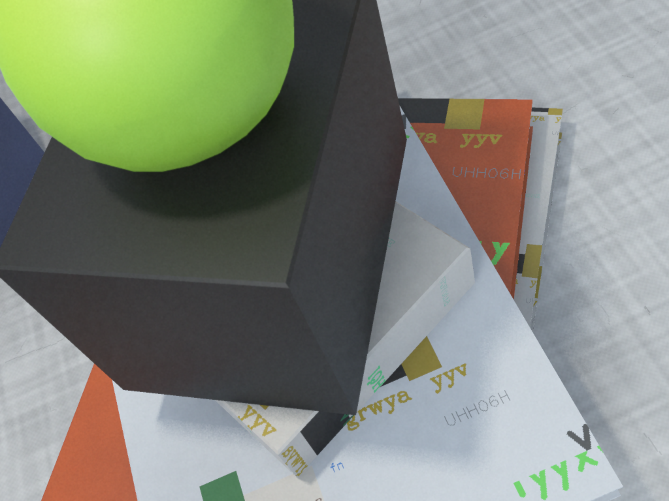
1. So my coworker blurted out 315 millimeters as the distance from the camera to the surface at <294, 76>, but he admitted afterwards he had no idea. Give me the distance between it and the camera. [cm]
approximately 21.5 cm
